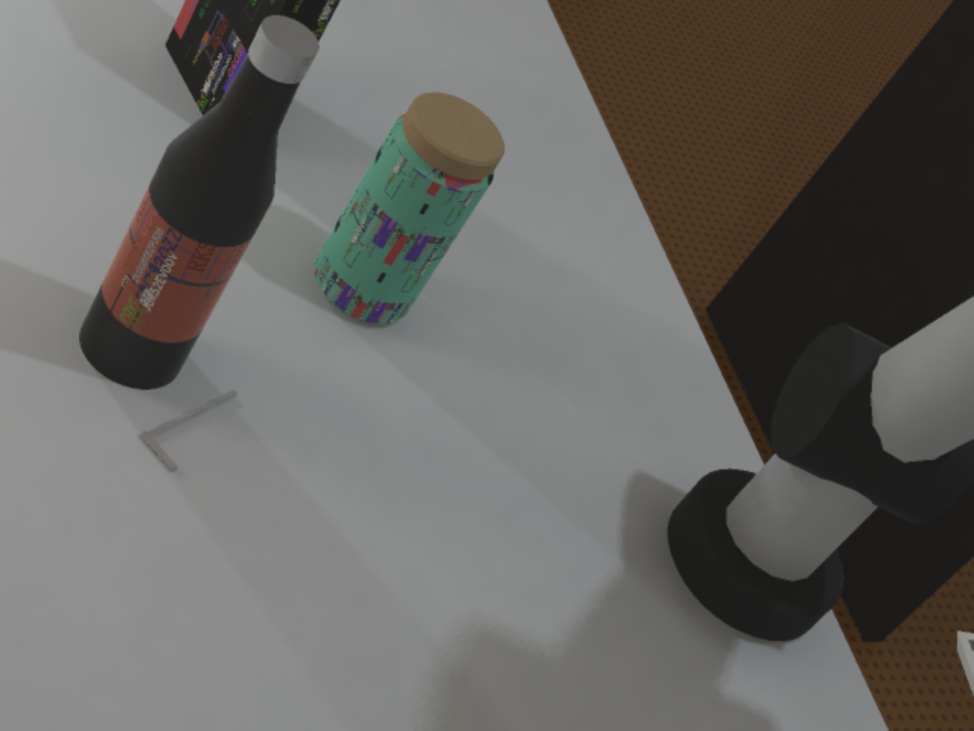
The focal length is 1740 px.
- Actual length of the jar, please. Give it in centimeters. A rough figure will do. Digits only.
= 15
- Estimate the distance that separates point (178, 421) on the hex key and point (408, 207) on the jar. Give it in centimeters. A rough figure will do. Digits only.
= 19
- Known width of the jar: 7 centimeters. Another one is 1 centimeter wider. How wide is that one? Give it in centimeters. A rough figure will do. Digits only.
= 8
